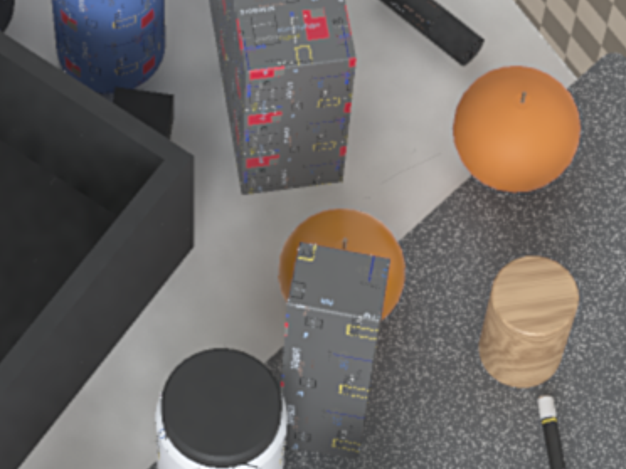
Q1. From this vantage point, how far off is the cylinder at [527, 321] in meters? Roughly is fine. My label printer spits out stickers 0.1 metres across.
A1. roughly 1.5 metres

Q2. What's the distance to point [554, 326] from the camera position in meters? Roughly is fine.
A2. roughly 1.5 metres

